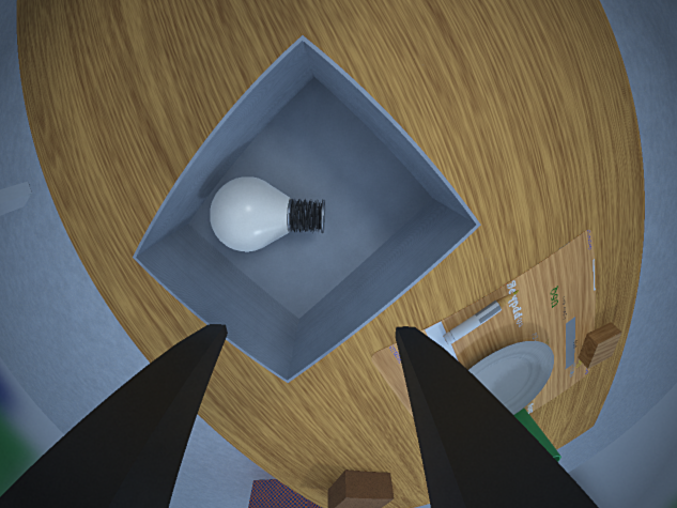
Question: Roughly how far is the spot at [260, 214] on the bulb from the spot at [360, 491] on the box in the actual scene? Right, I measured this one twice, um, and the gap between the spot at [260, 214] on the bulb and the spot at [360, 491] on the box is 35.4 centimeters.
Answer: 35.4 centimeters

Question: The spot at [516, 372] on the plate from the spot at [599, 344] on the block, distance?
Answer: ~10.8 centimeters

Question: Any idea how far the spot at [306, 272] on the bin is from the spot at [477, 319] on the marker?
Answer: ~13.6 centimeters

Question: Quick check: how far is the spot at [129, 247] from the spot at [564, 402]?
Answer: ~54 centimeters

